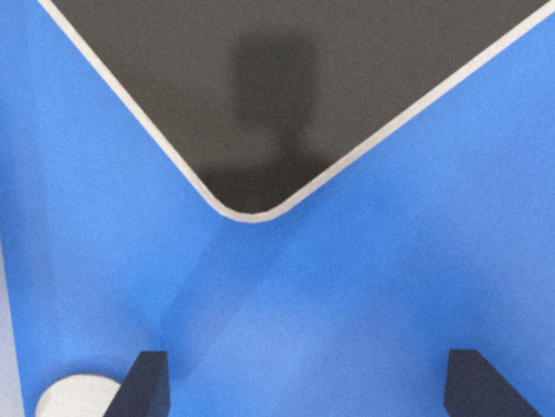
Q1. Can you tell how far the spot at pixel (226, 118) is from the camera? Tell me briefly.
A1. The depth is 74 millimeters.

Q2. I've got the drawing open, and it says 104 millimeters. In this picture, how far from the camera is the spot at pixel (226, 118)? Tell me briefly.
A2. Depth: 104 millimeters.

